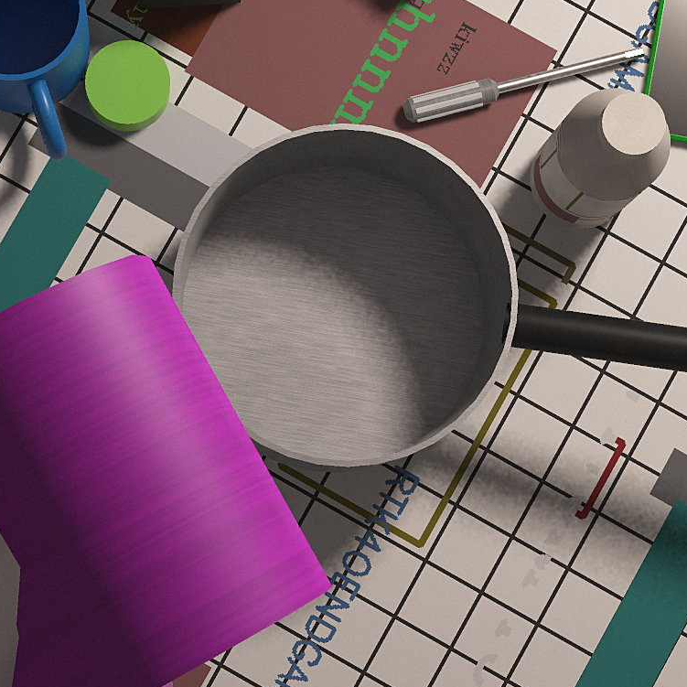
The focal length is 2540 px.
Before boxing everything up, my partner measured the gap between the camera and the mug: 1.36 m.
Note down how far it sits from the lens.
1.36 m.

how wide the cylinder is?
0.04 m.

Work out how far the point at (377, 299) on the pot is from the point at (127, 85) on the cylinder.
0.17 m.

